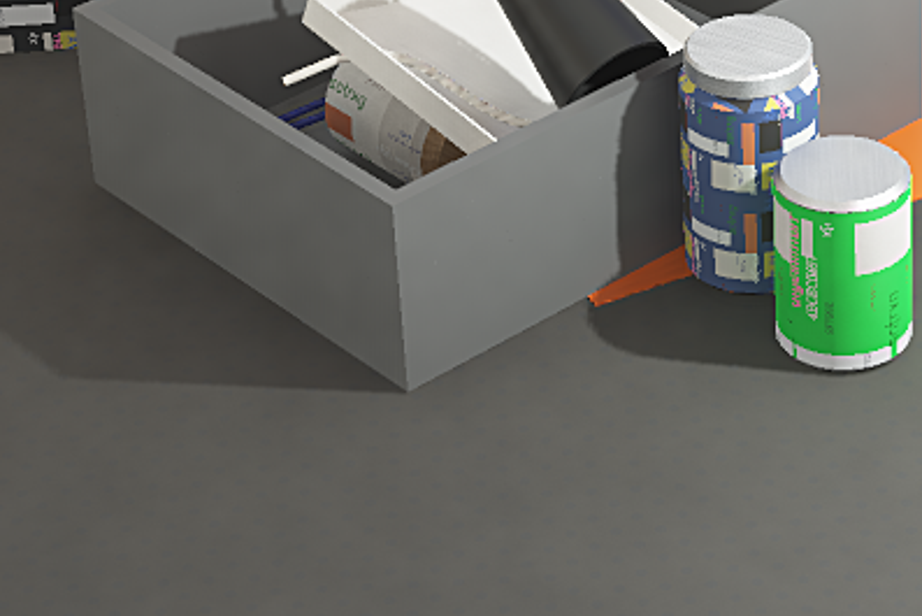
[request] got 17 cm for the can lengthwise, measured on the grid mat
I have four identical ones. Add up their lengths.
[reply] That would be 68 cm.
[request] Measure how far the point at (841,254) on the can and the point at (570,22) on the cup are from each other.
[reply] 28 cm
